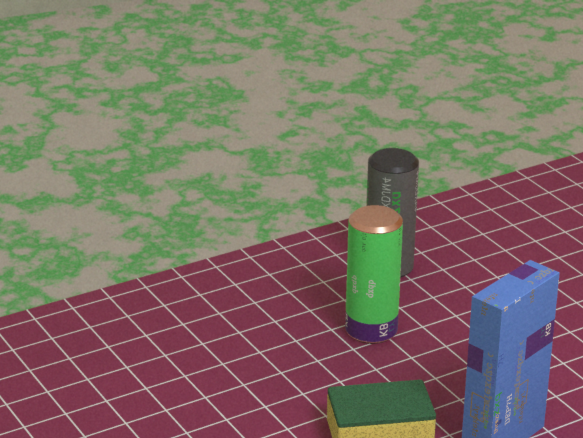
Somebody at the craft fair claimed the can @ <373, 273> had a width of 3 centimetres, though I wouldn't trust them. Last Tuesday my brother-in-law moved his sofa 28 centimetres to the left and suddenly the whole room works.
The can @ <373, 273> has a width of 5 centimetres.
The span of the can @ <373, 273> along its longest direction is 14 centimetres.
